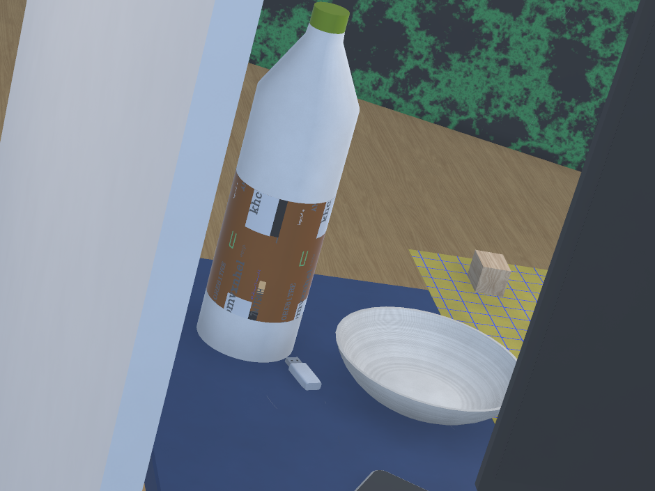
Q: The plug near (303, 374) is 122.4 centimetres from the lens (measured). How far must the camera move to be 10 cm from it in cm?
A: 112.4 cm
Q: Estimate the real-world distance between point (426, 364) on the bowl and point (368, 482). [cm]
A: 19 cm
